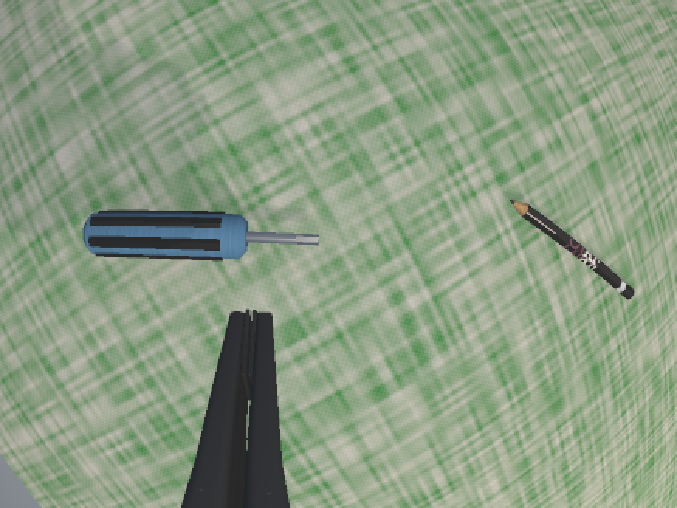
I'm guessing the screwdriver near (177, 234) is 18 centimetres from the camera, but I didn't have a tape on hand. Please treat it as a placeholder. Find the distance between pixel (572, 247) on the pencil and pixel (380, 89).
roughly 13.1 centimetres
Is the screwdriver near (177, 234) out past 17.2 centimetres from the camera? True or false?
false
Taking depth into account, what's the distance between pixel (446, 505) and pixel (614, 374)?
roughly 14 centimetres
